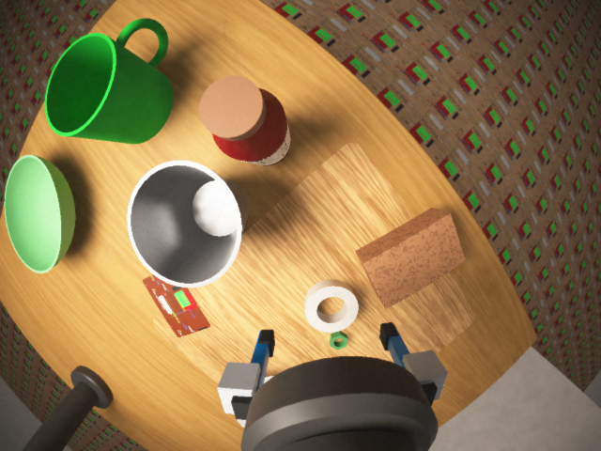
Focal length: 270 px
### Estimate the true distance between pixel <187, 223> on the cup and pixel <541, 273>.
197.8 cm.

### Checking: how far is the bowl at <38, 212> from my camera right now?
25.2 cm.

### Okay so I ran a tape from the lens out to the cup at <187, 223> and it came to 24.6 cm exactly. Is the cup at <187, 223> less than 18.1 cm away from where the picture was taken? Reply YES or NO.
NO.

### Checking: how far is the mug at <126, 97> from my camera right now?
16.4 cm.

